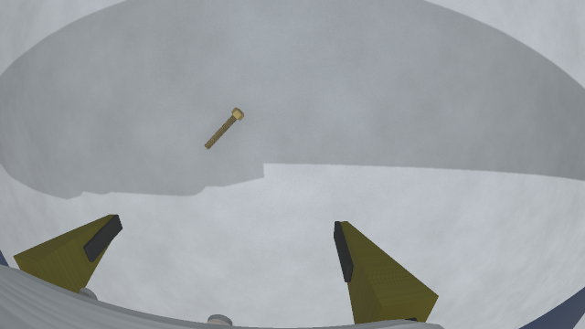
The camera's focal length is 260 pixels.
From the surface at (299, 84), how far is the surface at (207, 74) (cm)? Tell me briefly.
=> Close to 5.2 cm.
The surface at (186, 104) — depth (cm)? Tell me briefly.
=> About 13.9 cm.
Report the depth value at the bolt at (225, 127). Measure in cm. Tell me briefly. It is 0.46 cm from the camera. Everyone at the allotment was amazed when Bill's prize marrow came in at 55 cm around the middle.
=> I think there's been a mix-up: it looks like 13.8 cm, not 0.46 cm.
